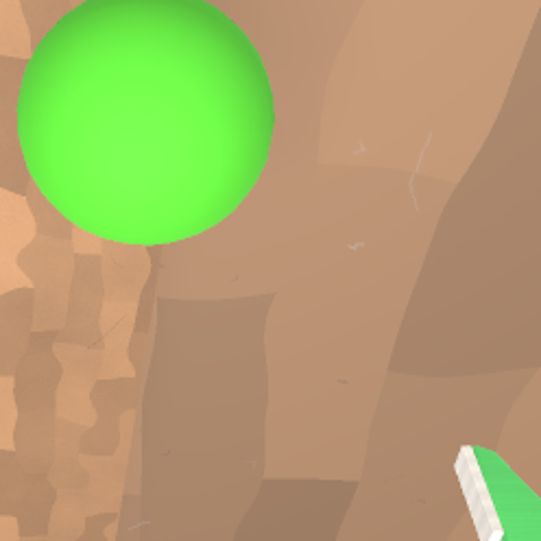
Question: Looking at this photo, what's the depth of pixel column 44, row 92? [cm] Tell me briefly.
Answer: It's about 16 centimeters away.

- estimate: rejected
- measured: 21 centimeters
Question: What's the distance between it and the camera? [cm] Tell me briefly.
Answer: Depth: 21 centimeters.

